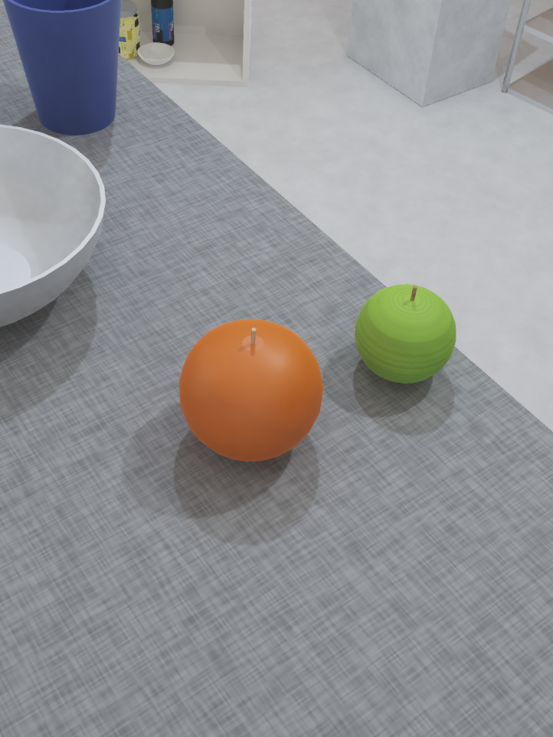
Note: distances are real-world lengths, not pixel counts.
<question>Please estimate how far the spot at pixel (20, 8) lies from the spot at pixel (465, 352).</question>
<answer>107.9 centimetres.</answer>
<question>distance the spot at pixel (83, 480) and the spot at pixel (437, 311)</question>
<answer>22.8 centimetres.</answer>
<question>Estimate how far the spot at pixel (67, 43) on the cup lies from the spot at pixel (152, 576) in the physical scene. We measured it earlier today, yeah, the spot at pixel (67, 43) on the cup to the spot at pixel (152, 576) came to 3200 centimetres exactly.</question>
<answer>About 41.5 centimetres, going by the photo. Is 3200 centimetres a typo?</answer>
